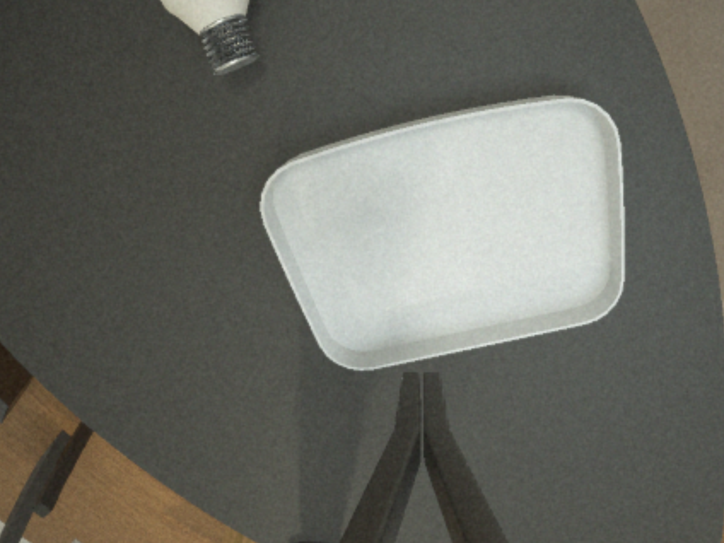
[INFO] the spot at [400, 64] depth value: 0.218 m
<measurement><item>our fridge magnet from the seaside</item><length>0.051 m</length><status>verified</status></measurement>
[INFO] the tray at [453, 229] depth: 0.258 m
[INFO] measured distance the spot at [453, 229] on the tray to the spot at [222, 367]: 0.217 m
